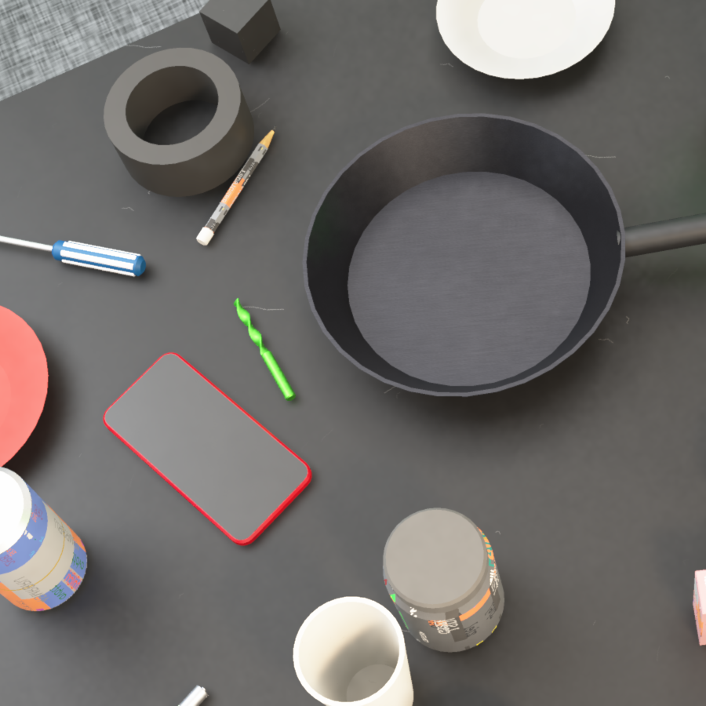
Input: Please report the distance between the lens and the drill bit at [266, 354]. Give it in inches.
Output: 47
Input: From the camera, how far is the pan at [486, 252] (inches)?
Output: 47.7
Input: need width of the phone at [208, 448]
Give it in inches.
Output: 3
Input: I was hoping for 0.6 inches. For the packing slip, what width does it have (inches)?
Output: 3
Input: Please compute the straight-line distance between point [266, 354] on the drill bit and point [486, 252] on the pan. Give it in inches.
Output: 7.3
